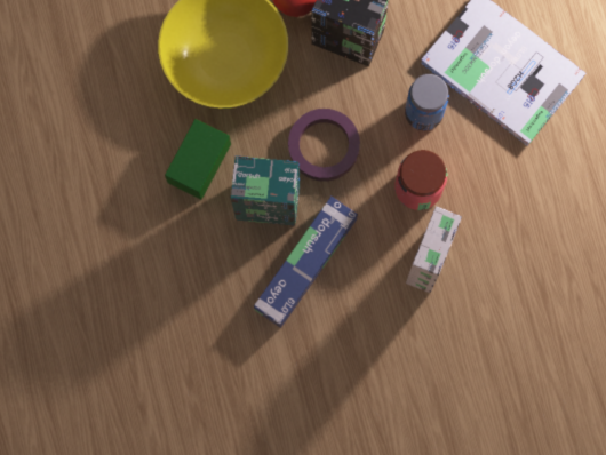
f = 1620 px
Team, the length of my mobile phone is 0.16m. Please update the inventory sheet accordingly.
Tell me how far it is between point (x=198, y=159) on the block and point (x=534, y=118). 0.52m
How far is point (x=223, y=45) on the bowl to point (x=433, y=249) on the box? 0.5m
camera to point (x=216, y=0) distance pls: 2.49m
